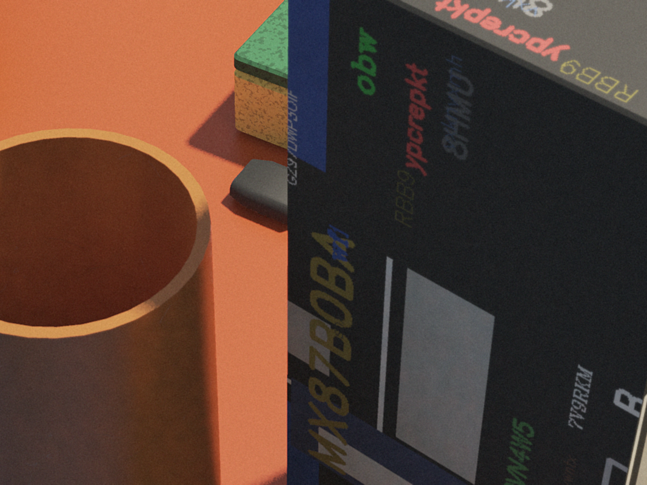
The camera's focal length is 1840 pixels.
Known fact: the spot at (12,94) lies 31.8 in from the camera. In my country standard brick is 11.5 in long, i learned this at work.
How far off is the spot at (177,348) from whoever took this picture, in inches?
The camera is 20.9 in from the spot at (177,348).
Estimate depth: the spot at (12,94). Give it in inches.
31.8 in from the camera.
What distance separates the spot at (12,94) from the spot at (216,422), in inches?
Straight line: 10.6 in.
